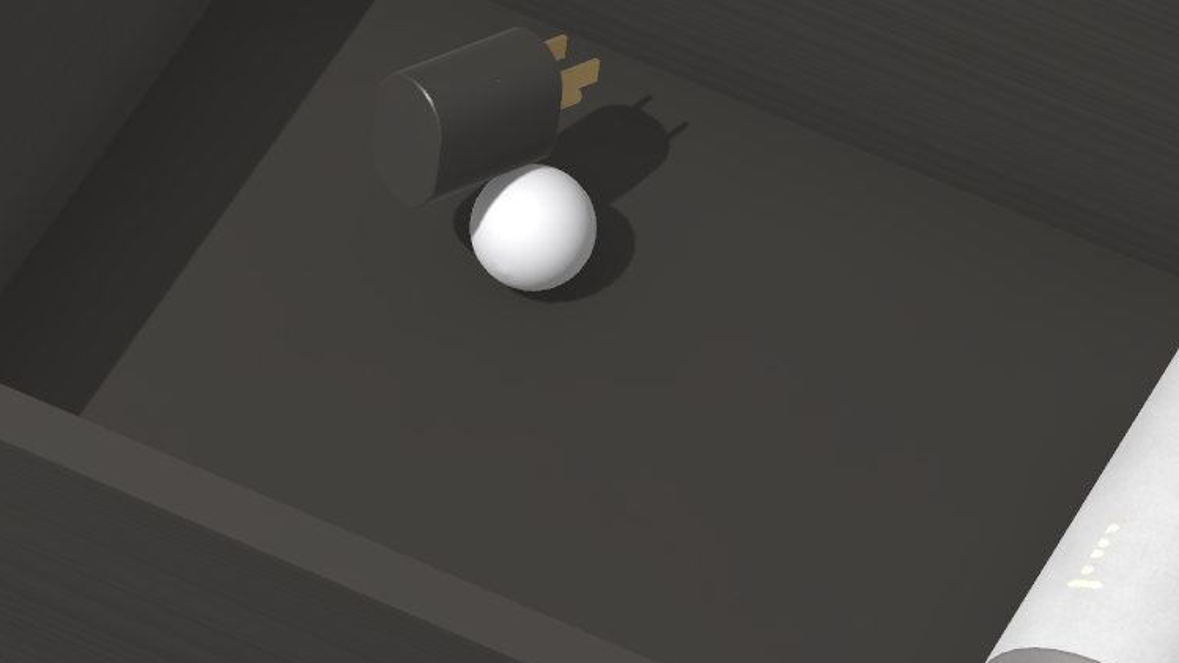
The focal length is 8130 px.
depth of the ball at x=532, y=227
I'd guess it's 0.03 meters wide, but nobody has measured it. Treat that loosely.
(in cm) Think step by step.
Physical size ≈ 3.1 cm
Endpoints: (476, 251), (590, 206)
Size in pixels = √((590 - 476)² + (251 - 206)²) = 123 px
Distance from the camera = focal length · physical size / size in pixels = 8130 · 3.1 / 123 = 204.9 cm
